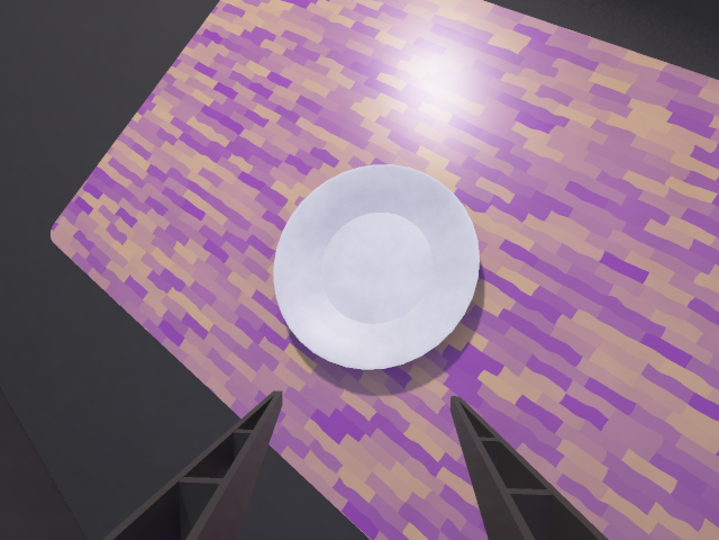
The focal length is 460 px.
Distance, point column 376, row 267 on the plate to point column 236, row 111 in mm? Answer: 238 mm.
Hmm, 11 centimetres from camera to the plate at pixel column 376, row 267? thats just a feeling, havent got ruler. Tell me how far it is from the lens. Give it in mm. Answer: 393 mm.
